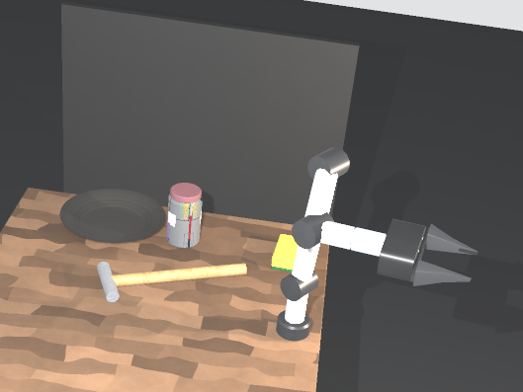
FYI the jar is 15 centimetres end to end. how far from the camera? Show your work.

Real size = 15.0 cm (from the question)
Edges: (182, 248), (186, 183)
Size in the image = sqrt((186 - 182)^2 + (248 - 183)^2) = 65 px
Focal length: about 1010 px
Distance from the camera = focal length * real size / size in the image = 1010 * 15.0 / 65 = 233.1 cm
